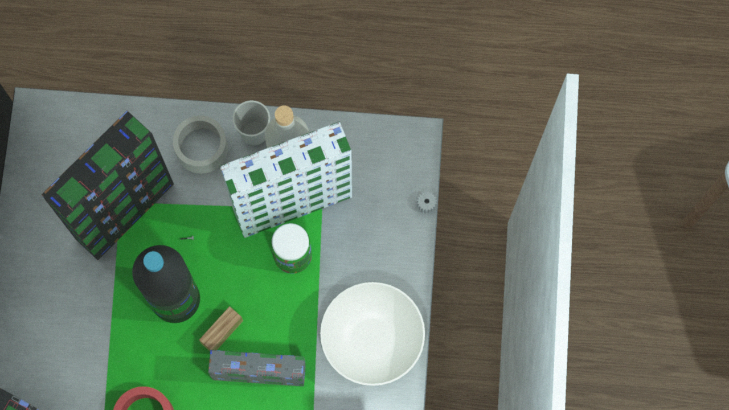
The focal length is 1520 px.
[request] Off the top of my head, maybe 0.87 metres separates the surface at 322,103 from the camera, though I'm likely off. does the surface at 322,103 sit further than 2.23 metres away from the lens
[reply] yes
